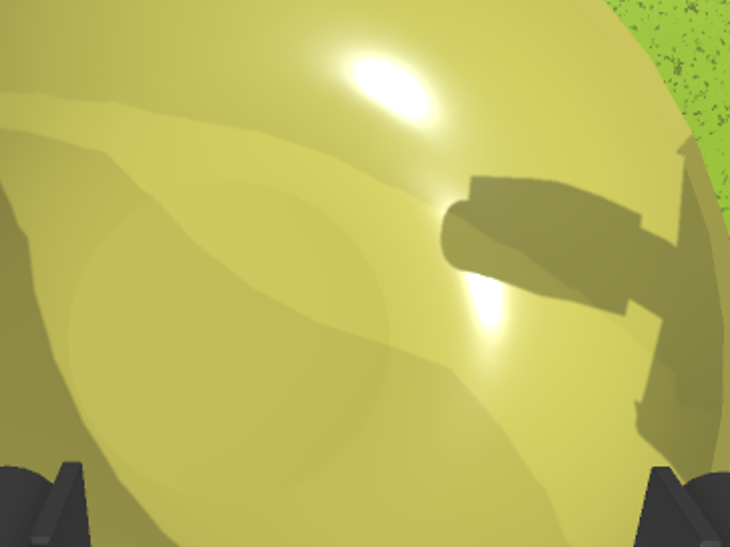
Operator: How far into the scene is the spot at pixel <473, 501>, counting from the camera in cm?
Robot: 17.6 centimeters.
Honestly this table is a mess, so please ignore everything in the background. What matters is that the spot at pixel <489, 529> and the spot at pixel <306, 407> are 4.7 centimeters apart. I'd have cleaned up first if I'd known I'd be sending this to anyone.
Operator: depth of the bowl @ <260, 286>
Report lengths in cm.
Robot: 18.1 centimeters.
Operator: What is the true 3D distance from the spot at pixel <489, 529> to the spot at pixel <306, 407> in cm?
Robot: 4.7 centimeters.
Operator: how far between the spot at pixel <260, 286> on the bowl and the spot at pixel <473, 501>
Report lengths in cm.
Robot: 6.6 centimeters.
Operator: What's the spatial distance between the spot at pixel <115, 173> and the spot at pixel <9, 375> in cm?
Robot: 5 centimeters.
